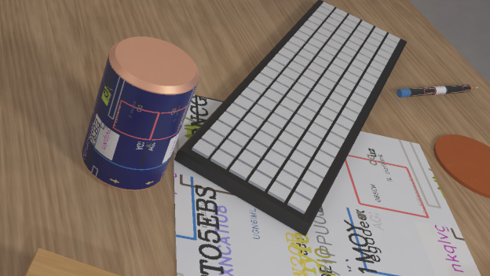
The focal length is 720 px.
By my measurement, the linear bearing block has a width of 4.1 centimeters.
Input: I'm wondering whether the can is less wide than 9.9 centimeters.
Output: yes
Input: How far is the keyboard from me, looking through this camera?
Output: about 72.6 centimeters
